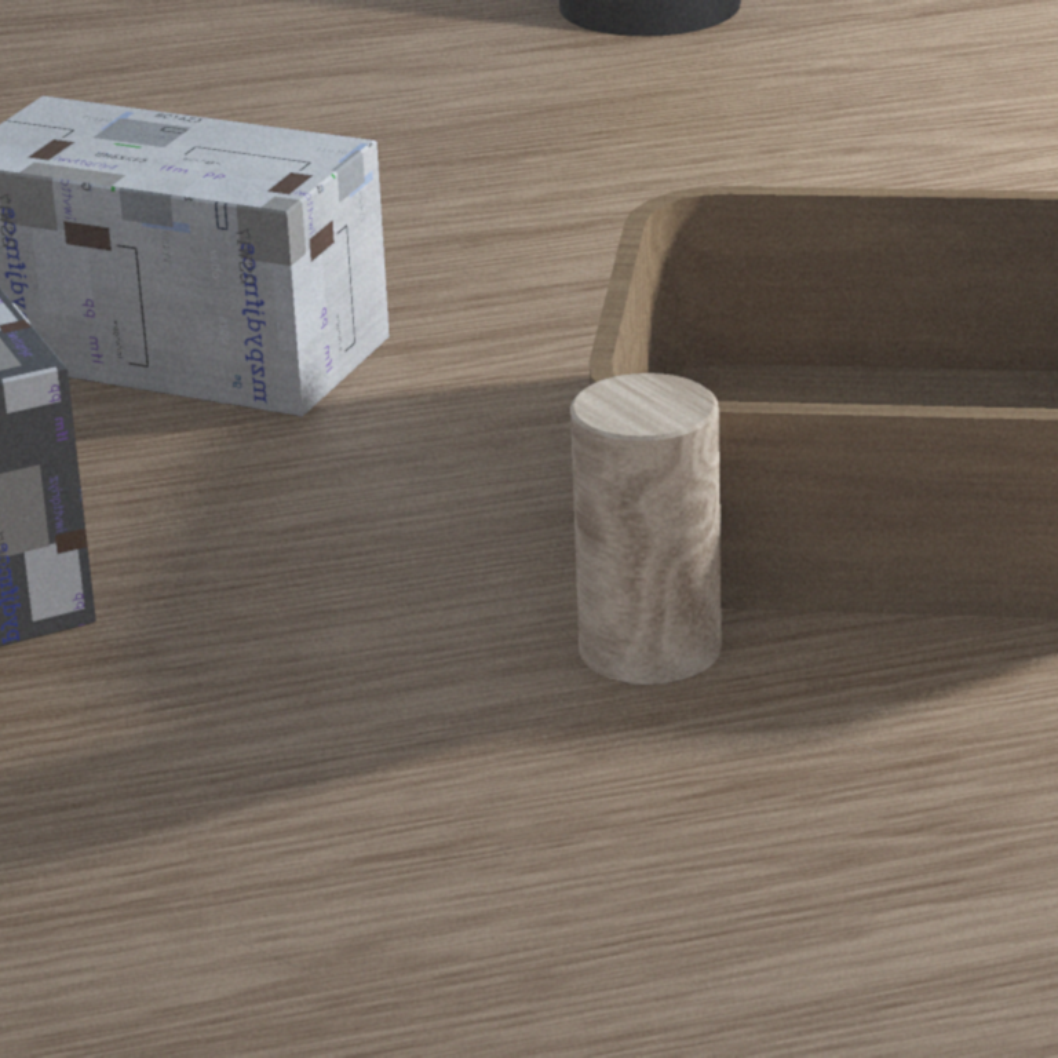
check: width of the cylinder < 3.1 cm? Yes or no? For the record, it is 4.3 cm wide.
No.
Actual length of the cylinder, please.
9.4 cm.
